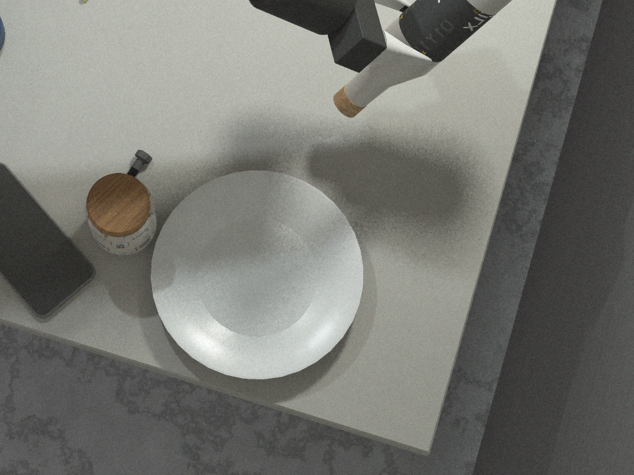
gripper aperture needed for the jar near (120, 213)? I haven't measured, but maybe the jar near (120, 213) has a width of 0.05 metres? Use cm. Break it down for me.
Depth ≈ 165.2 cm
Edges: (89, 224), (153, 203)
Size in pixels = √((153 − 89)² + (224 − 203)²) = 67 px
Focal length ≈ 1710 px
True size = depth × size in pixels / focal length = 165.2 × 67 / 1710 = 6.5 cm
